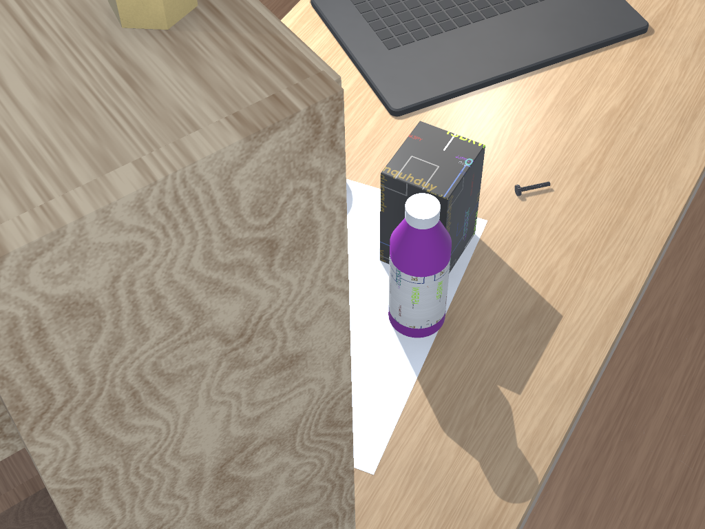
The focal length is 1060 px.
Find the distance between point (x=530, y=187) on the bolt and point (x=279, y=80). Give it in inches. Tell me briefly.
Roughly 29.4 inches in a straight line.
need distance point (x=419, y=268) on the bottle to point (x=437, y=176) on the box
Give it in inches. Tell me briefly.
3.7 inches
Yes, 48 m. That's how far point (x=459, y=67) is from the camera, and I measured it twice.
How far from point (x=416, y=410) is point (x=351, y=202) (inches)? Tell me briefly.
Approximately 10.3 inches.
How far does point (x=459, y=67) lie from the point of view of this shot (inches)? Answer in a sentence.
48 m can't be right. It looks like about 48.5 inches.
